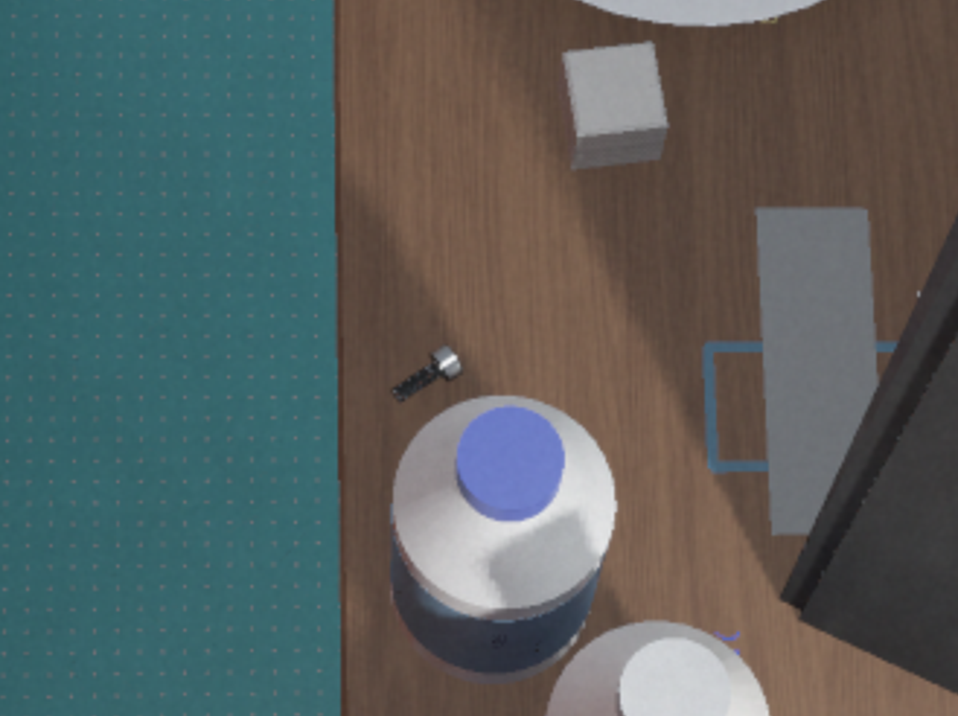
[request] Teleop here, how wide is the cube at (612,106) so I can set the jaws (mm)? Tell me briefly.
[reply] About 32 millimeters.
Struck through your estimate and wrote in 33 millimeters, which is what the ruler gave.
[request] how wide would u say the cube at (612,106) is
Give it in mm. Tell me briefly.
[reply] 33 millimeters wide.
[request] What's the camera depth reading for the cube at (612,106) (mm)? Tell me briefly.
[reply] 989 millimeters from the camera.
